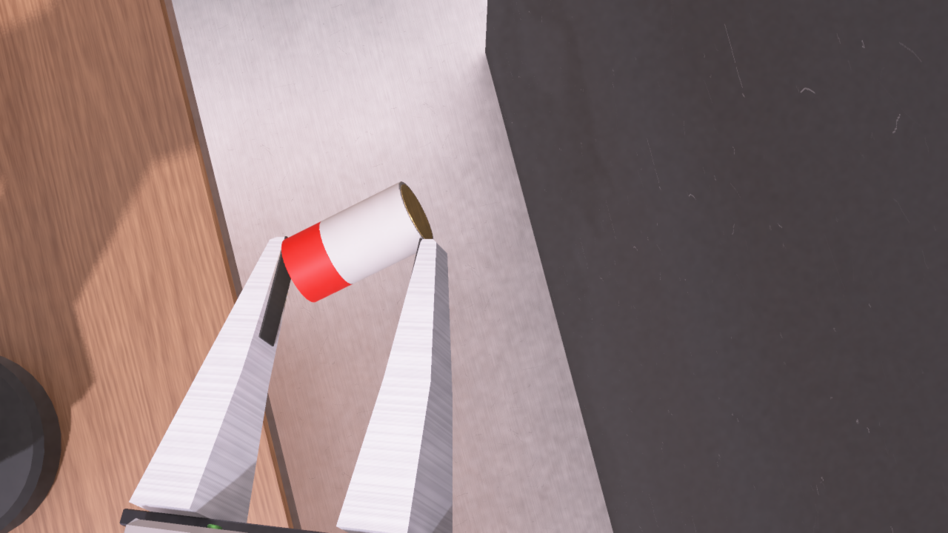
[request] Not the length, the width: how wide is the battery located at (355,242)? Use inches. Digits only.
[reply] 1
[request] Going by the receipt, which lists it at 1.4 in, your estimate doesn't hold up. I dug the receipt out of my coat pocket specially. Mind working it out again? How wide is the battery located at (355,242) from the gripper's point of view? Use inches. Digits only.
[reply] 1.4
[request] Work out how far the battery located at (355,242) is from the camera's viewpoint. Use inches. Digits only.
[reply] 27.2
